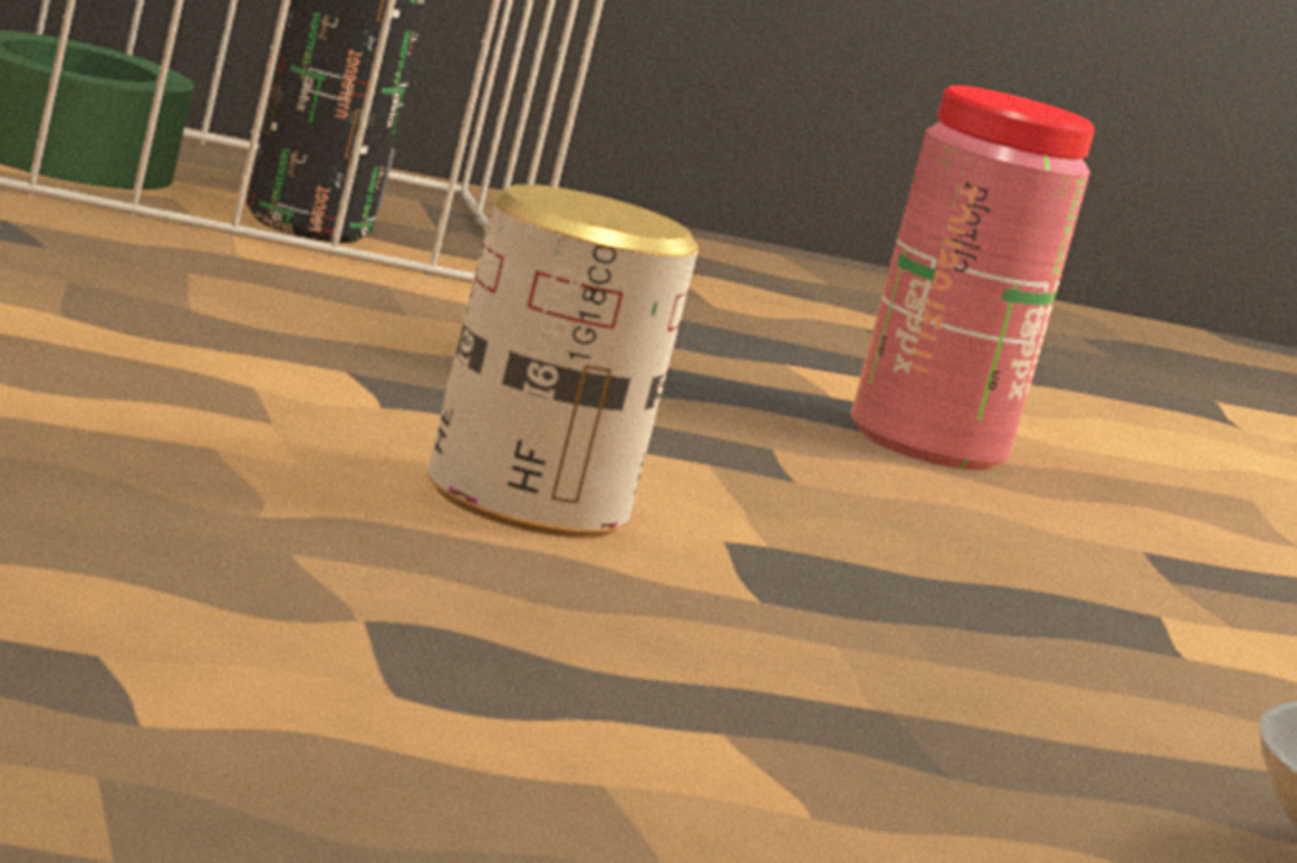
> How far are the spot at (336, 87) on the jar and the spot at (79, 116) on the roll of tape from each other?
About 12.1cm
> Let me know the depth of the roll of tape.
About 157.4cm
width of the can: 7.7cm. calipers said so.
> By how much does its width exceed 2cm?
5.7cm
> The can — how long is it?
About 12.9cm
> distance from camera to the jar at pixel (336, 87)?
About 164.5cm
